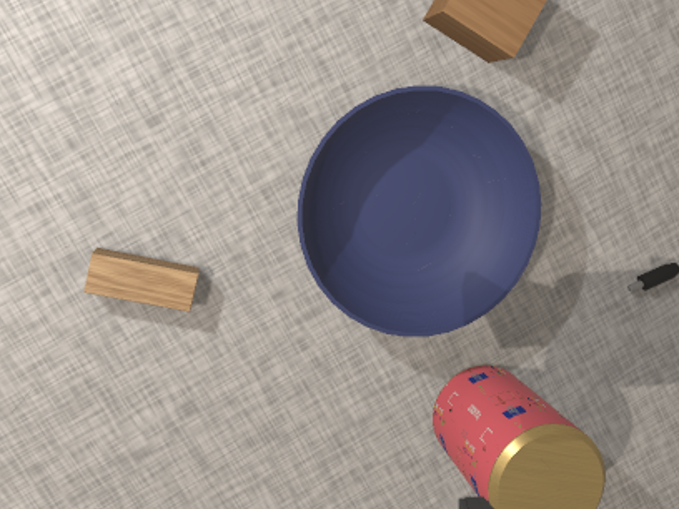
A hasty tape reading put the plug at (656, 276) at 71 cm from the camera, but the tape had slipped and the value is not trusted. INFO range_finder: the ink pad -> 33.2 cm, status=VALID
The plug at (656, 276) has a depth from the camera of 52.5 cm.
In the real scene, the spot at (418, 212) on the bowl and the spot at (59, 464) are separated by 29.4 cm, point to point.
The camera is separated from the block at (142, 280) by 44.5 cm.
